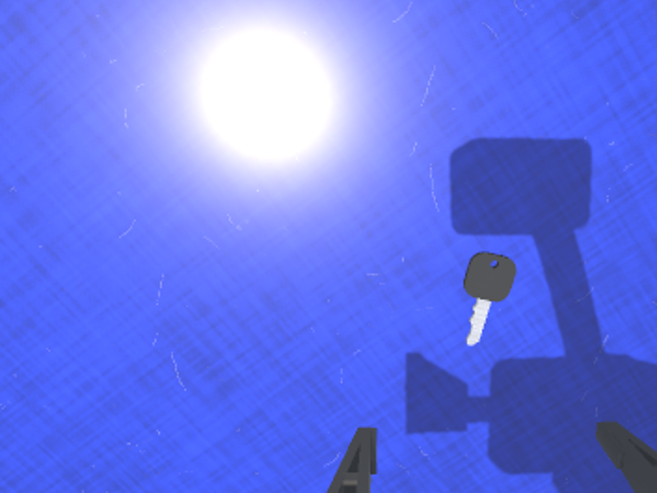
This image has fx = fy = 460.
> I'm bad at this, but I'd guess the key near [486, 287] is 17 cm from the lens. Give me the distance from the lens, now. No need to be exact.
approx. 22 cm
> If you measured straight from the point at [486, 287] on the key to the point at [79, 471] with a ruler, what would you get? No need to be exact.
approx. 24 cm
